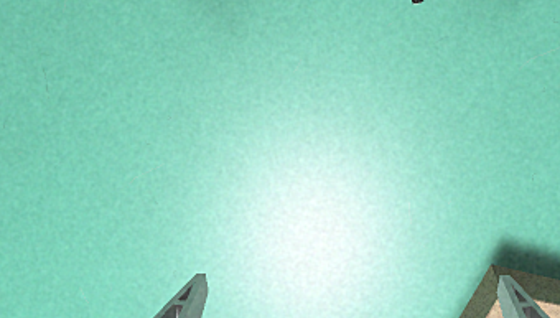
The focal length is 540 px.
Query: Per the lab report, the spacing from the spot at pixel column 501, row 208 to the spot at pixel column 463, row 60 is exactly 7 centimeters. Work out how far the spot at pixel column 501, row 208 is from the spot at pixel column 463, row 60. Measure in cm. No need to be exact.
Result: 7
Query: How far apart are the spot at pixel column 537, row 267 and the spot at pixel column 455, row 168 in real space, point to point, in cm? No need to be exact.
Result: 7
